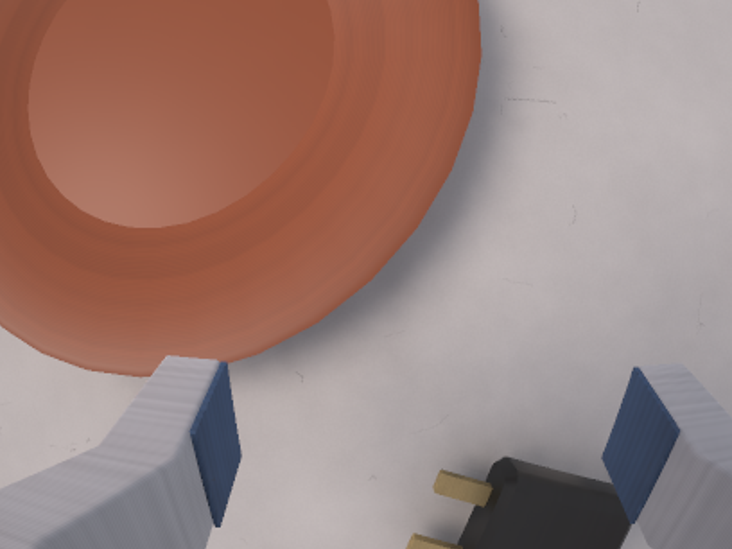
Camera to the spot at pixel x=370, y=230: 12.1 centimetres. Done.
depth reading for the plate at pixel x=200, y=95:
13.7 centimetres
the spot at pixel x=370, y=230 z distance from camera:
12.1 centimetres
